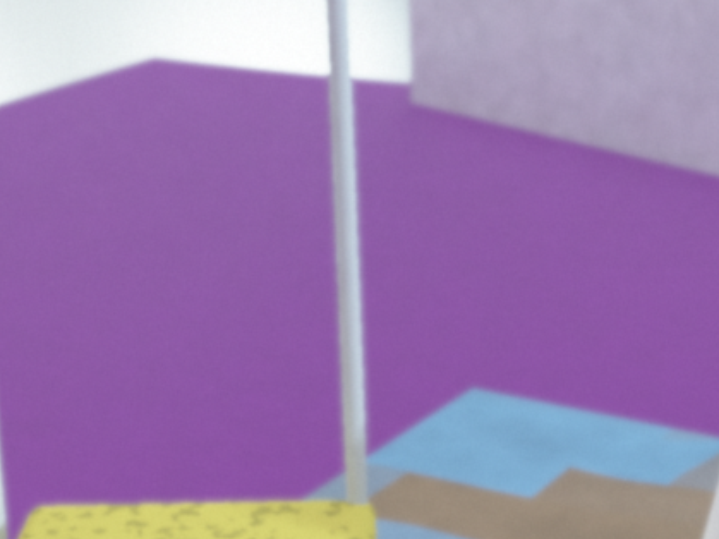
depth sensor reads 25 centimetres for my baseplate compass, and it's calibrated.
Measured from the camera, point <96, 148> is 528.9 centimetres away.
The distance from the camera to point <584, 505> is 89.3 centimetres.
